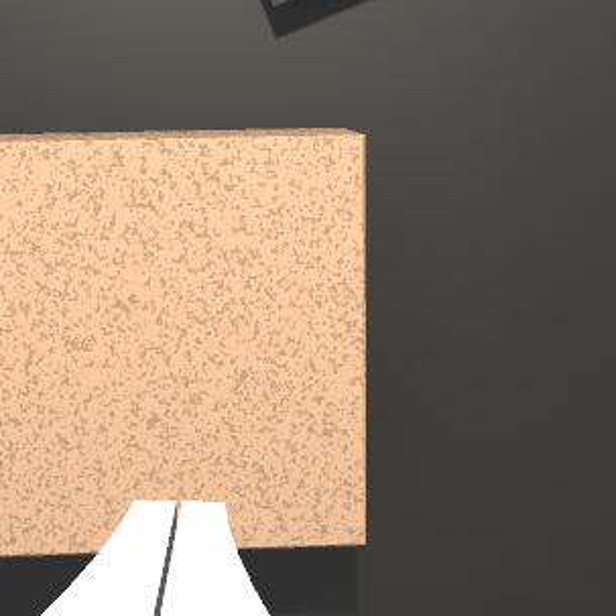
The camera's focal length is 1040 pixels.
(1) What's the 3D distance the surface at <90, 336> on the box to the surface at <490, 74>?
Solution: About 140 millimeters.
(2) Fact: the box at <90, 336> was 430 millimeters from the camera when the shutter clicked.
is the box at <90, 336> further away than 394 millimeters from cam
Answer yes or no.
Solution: Yes.
